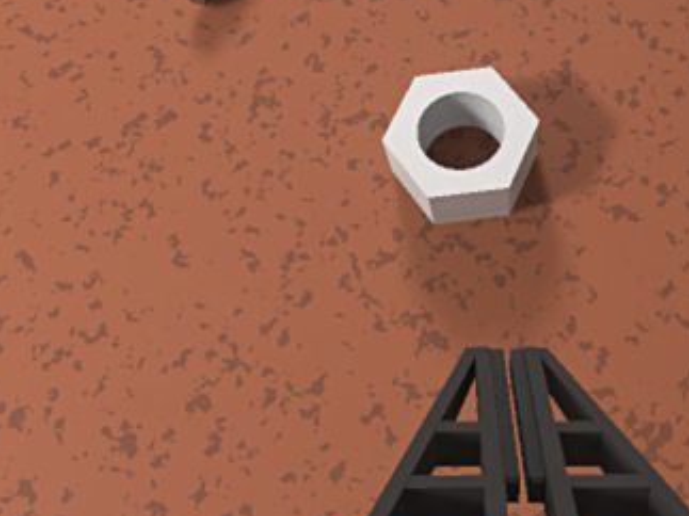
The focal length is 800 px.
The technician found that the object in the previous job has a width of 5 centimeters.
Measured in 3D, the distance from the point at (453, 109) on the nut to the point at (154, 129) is 10 centimeters.
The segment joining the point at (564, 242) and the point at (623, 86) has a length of 6 centimeters.
